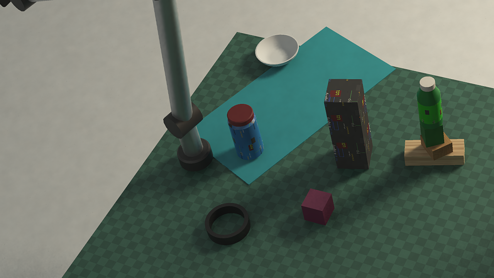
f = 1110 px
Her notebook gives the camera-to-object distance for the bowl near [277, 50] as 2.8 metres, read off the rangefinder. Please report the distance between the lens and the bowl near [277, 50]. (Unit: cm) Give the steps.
Distance ~ 280.0 cm (given)
There's nothing to calculate: the depth is 280.0 cm.
